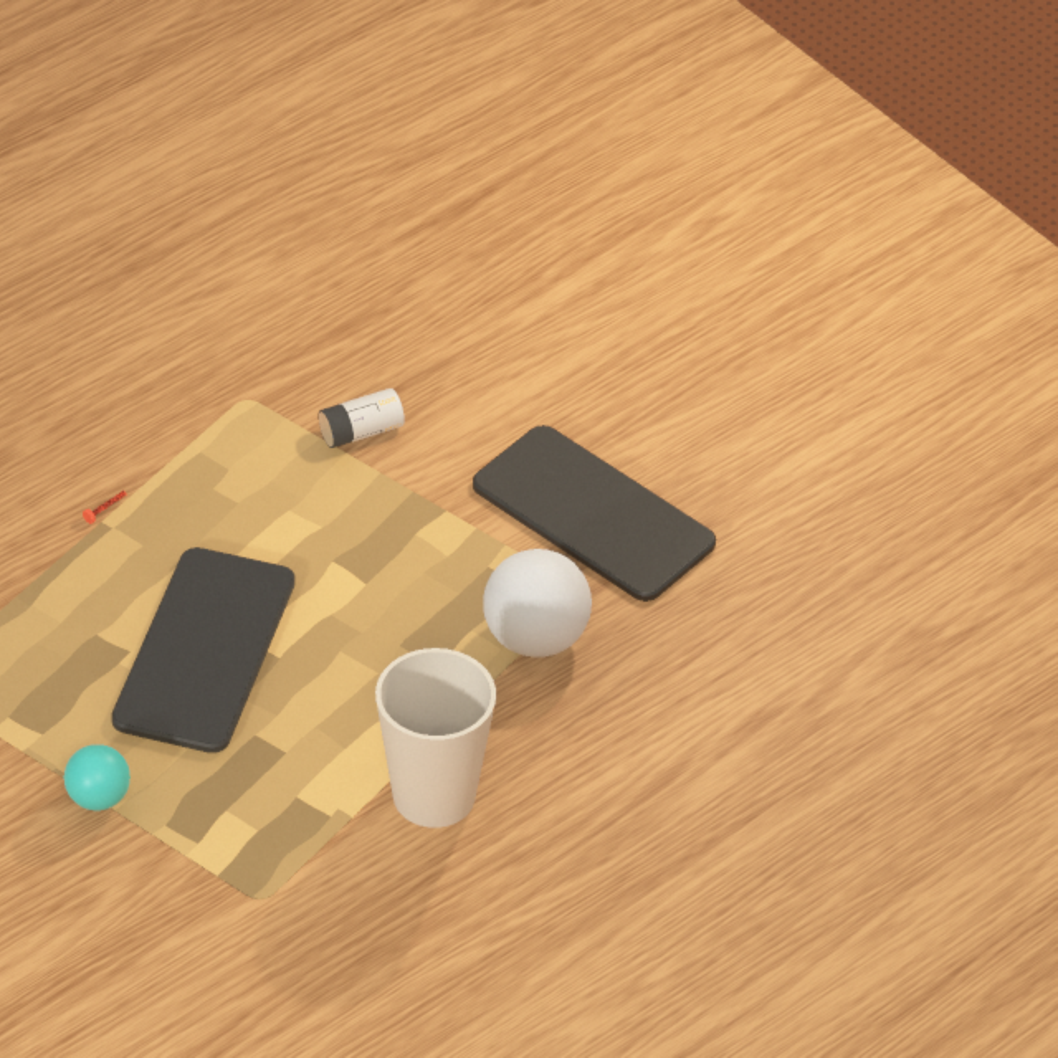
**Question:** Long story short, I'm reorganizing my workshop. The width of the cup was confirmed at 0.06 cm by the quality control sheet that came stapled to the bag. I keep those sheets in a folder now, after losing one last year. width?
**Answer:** 0.06 cm can't be right. It looks like about 0.06 m.

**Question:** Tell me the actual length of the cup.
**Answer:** 0.11 m.

